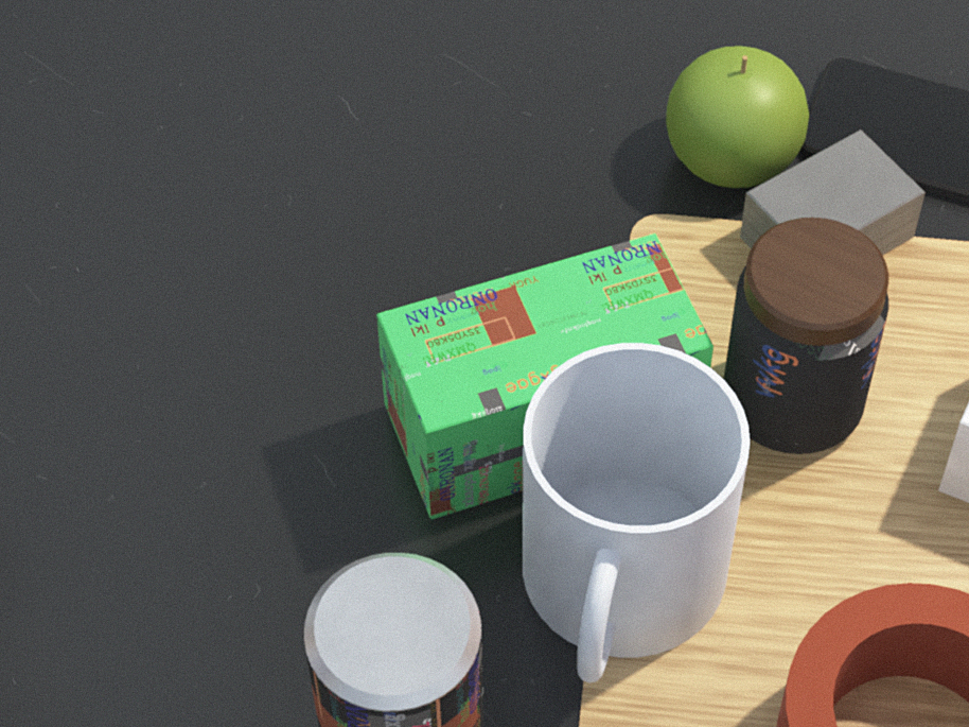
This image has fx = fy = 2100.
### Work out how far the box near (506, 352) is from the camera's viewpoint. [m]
0.913 meters.

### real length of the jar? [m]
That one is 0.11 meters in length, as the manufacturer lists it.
0.11 meters.

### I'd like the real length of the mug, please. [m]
0.135 meters.

